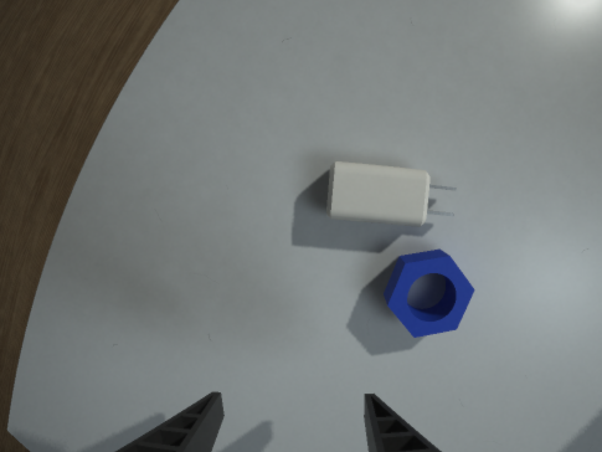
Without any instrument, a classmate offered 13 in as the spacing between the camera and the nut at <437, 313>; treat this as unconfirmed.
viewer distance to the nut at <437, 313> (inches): 7
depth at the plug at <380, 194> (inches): 7
